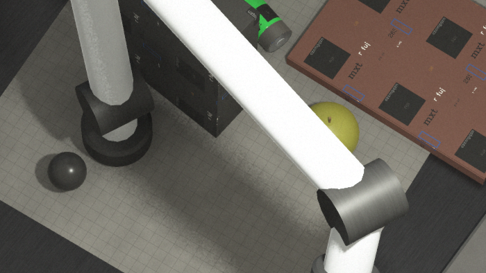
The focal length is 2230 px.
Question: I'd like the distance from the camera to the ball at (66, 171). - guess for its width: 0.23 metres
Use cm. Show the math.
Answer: Physical size: about 3.9 cm
Endpoints: (47, 171), (86, 171)
Size in pixels = 86 - 47 = 39 px
Distance from the camera = focal length * physical size / size in pixels = 2230 * 3.9 / 39 = 223.0 cm
